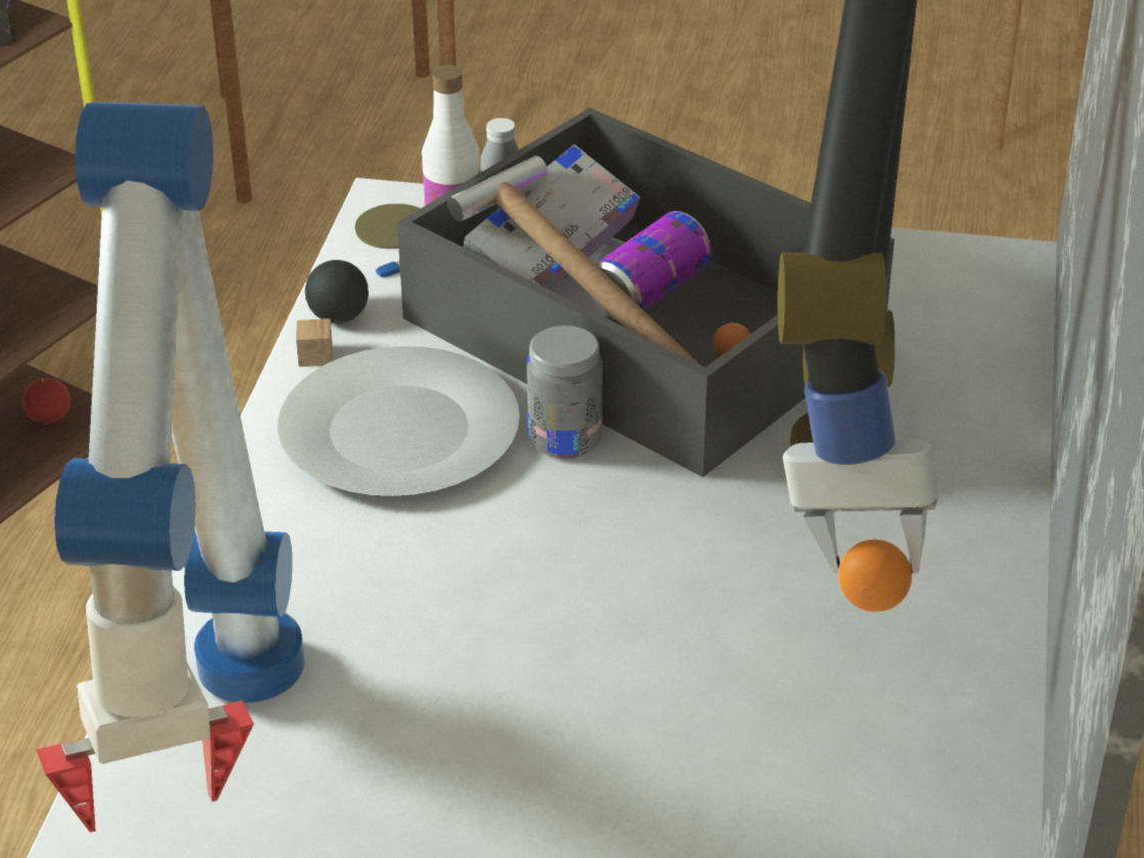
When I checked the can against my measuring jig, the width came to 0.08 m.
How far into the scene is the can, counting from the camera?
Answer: 2.74 m.
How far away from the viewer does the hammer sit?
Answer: 2.74 m.
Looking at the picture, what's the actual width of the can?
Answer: 0.08 m.
